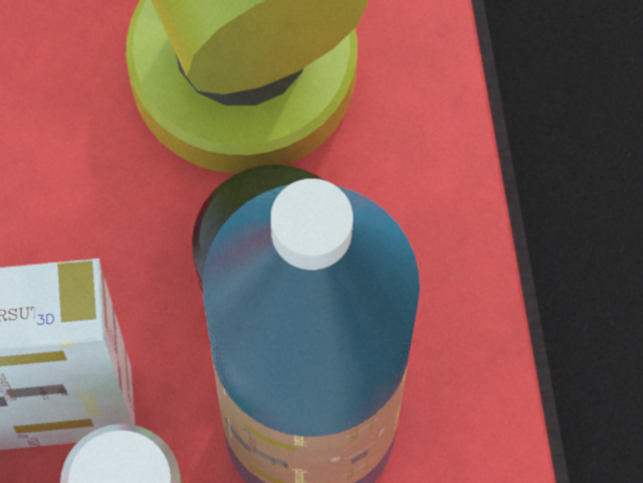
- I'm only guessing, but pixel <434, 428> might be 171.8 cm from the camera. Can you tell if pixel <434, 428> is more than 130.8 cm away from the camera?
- no
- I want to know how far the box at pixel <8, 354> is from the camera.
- I'd say 87.1 cm.
